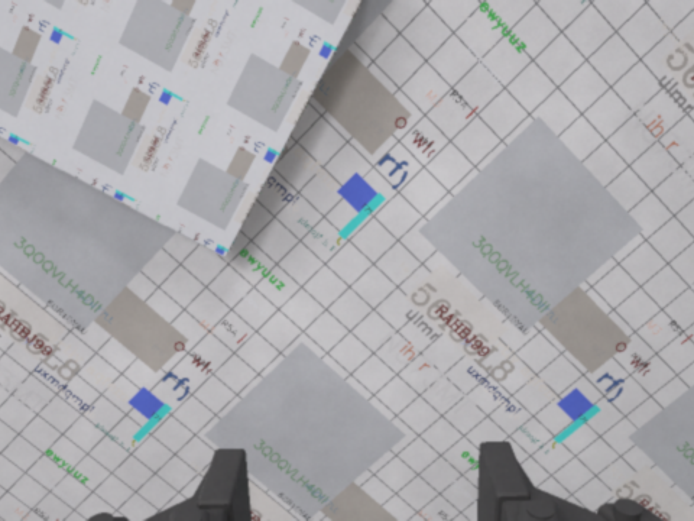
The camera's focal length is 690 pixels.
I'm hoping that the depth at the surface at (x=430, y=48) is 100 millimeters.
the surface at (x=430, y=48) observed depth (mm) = 338
